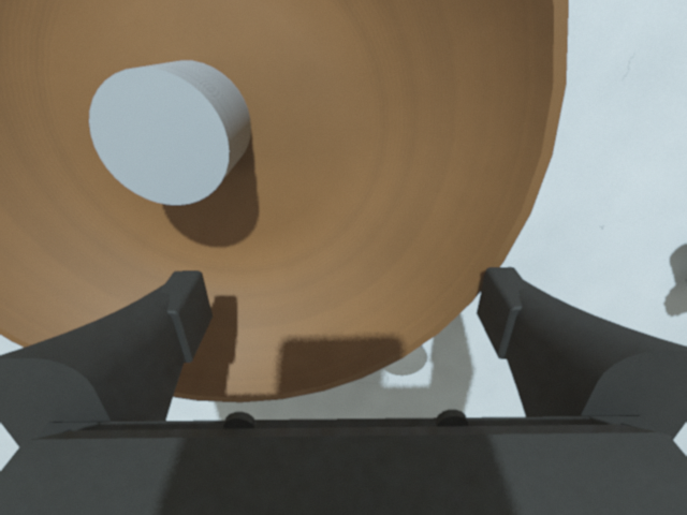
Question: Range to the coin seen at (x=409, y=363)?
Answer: 17.9cm

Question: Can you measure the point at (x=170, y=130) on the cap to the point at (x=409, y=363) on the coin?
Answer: 14.2cm

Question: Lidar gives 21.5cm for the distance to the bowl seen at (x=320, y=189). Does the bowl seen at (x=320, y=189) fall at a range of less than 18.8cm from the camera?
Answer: Nope

